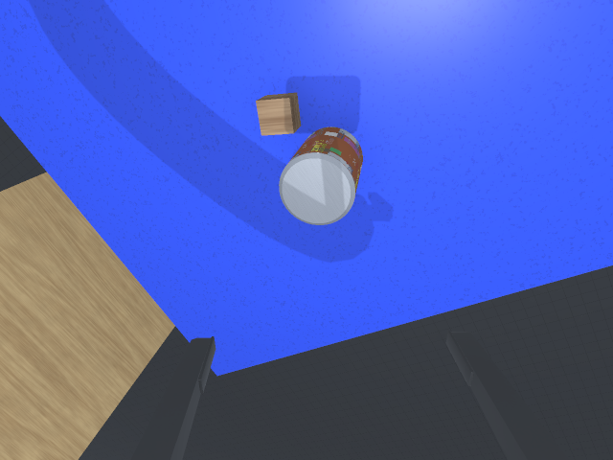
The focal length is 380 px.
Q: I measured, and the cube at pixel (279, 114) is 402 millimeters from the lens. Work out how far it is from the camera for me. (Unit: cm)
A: 40.2 cm
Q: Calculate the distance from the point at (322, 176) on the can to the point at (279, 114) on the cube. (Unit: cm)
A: 10.2 cm
